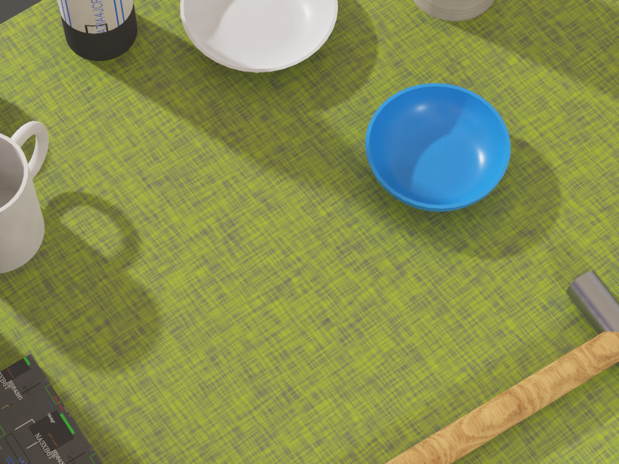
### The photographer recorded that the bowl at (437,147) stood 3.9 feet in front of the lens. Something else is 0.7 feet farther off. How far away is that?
That comes to 4.6 feet.

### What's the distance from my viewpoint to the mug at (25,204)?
The camera is 3.6 feet from the mug at (25,204).

